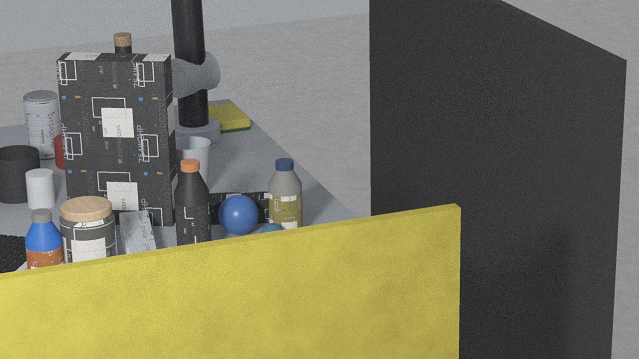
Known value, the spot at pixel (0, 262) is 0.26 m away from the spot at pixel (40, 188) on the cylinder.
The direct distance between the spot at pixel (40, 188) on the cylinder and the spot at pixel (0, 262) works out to 0.26 m.
